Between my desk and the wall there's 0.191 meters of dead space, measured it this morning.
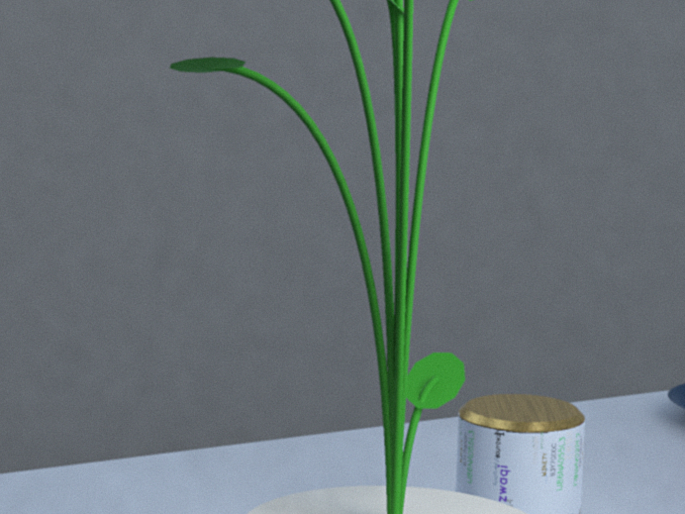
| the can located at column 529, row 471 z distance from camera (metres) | 1.207 |
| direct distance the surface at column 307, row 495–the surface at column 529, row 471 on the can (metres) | 0.242 |
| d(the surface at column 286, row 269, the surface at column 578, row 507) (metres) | 3.223 |
